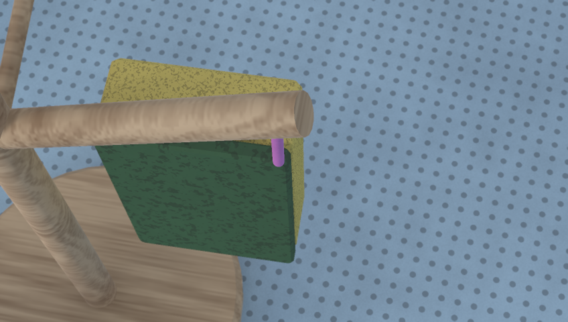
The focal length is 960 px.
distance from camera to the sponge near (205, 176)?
Around 31.5 centimetres.

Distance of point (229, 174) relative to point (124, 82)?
Around 4.5 centimetres.

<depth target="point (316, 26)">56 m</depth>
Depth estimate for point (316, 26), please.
I think there's been a mix-up: it looks like 56 centimetres, not 56 m.

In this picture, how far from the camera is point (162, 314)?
Around 47.6 centimetres.

